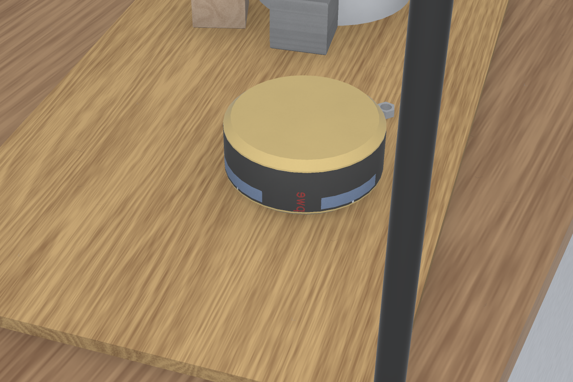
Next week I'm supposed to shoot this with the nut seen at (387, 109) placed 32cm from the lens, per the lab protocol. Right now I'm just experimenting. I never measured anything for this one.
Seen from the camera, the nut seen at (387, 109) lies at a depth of 57.4cm.
